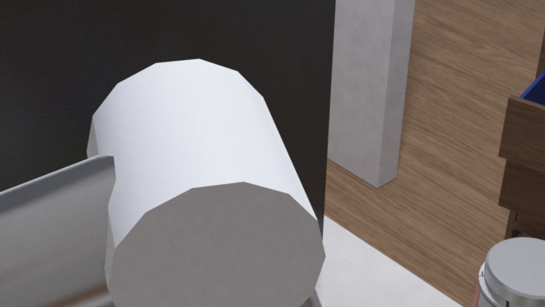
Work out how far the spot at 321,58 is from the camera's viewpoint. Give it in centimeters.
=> 92.8 centimetres
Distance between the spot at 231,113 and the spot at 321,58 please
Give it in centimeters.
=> 45.1 centimetres
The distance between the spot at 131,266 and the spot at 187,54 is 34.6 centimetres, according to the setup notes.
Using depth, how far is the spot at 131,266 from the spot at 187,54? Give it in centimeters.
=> 34.6 centimetres
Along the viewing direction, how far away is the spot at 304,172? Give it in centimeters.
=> 98.7 centimetres
